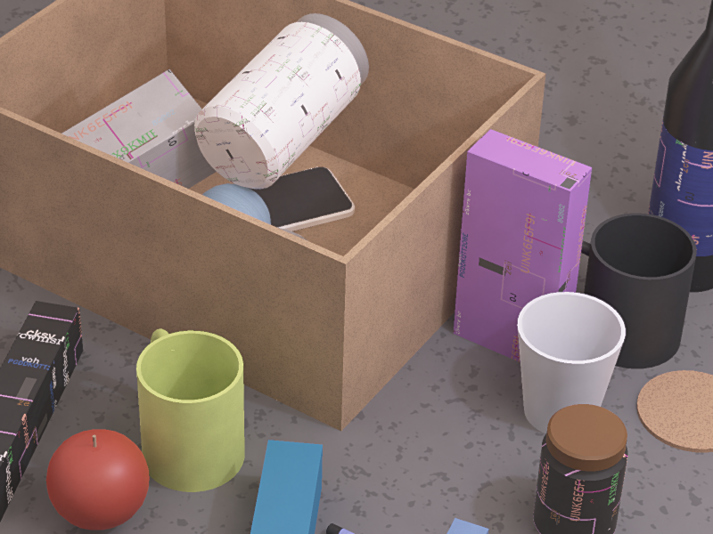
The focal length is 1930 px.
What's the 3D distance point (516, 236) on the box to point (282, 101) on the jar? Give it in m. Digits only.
0.2
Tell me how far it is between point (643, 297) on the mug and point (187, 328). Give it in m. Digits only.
0.4
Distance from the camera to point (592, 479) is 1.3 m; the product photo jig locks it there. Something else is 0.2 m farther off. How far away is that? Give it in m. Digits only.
1.5
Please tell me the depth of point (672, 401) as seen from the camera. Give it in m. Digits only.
1.5
